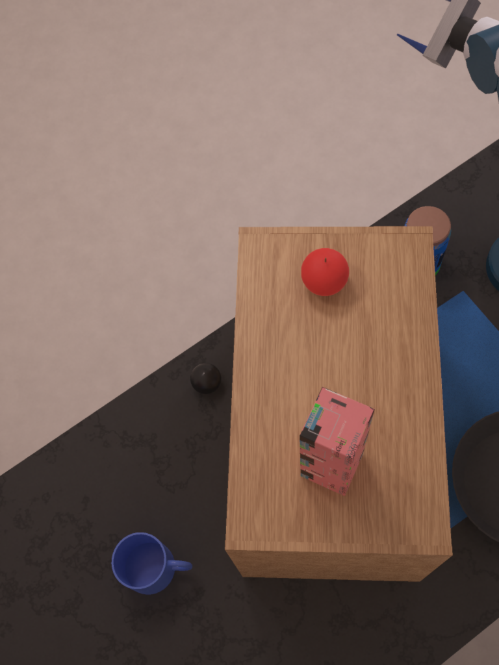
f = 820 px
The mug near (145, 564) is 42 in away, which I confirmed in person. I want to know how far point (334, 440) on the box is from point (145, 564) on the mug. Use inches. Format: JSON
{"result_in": 18.6}

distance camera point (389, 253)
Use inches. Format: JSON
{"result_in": 37}

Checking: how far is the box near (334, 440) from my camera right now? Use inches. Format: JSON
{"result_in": 27.5}

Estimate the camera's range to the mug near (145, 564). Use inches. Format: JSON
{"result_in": 42}

